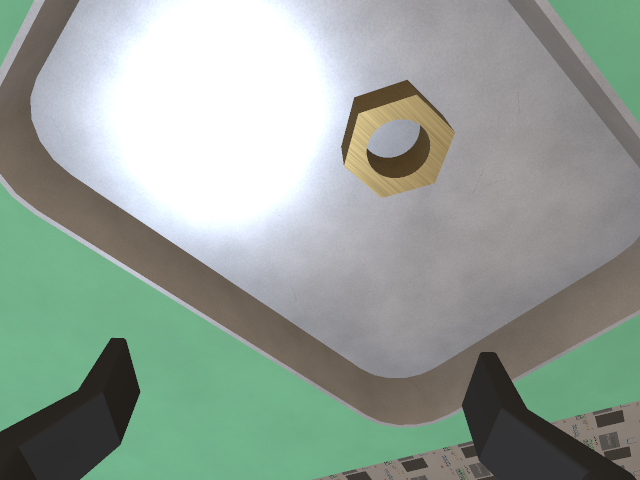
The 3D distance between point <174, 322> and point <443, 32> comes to 0.2 metres.
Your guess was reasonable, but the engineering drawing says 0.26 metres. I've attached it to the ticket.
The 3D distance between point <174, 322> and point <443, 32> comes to 0.26 metres.
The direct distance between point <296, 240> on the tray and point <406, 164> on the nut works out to 0.09 metres.
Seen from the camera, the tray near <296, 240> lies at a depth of 0.3 metres.
